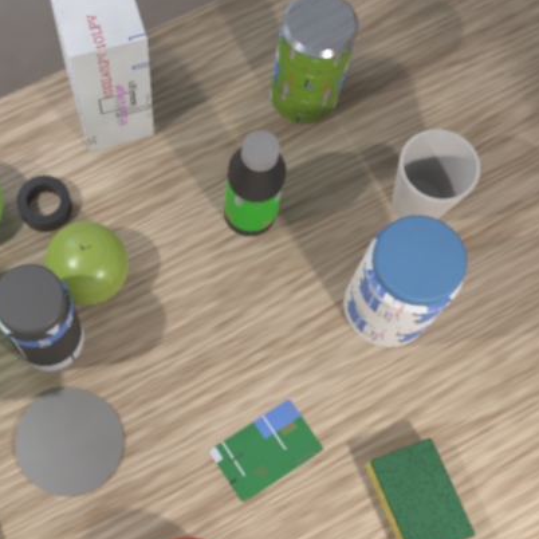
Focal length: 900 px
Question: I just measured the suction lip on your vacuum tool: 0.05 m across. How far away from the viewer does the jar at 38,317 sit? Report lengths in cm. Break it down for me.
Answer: Physical size ≈ 5.8 cm
Endpoints: (5, 334), (71, 301)
Size in pixels = sqrt((71 - 5)^2 + (334 - 301)^2) = 74 px
Distance = focal length * physical size / size in pixels = 900 * 5.8 / 74 = 70.5 cm
